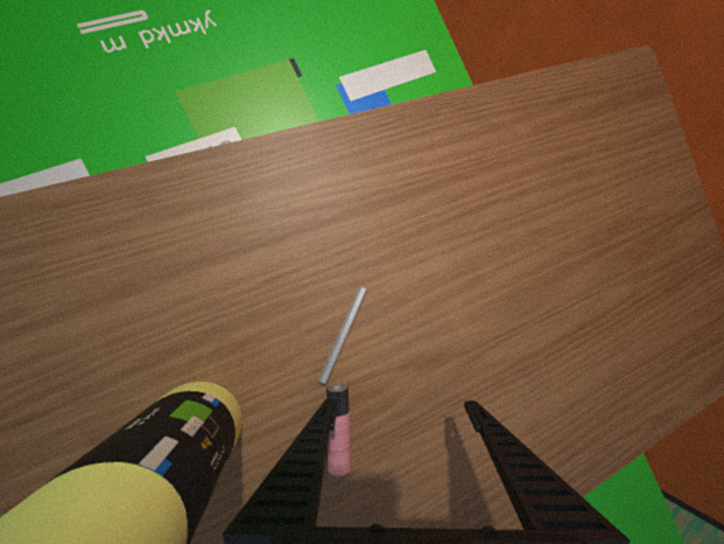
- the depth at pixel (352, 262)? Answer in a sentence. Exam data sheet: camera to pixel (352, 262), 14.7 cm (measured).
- Pixel (352, 262) has a depth from the camera of 14.7 cm.
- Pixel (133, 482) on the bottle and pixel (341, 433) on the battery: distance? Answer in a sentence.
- The direct distance between pixel (133, 482) on the bottle and pixel (341, 433) on the battery works out to 8.3 cm.
